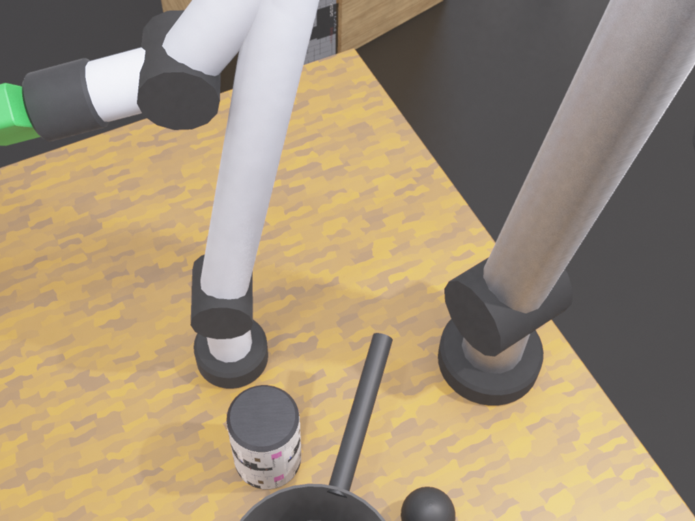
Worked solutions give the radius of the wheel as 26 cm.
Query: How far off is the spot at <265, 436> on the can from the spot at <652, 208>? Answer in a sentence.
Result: The Euclidean distance from the spot at <265, 436> on the can to the spot at <652, 208> measures 158.6 cm.
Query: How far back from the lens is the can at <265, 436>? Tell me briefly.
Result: The can at <265, 436> sits 92.3 cm from the camera.
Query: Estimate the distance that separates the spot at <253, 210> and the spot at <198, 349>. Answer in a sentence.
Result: Measured in 3D, the distance from the spot at <253, 210> to the spot at <198, 349> is 28.9 cm.
